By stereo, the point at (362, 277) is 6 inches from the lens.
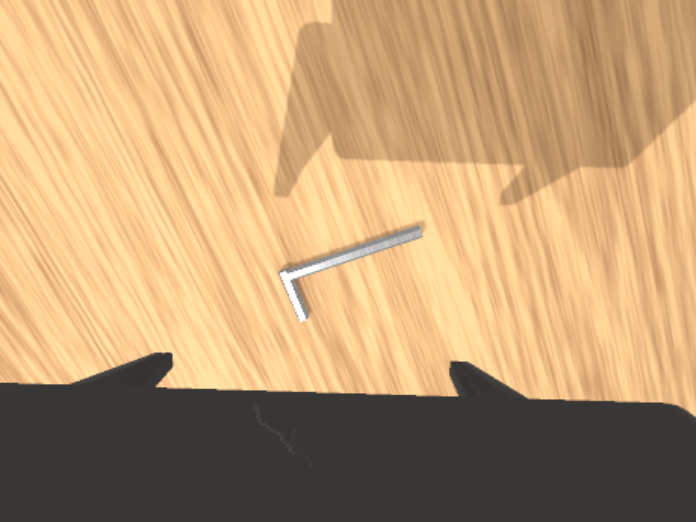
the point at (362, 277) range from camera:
6 inches
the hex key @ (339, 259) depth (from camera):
6 inches
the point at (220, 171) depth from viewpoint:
6 inches
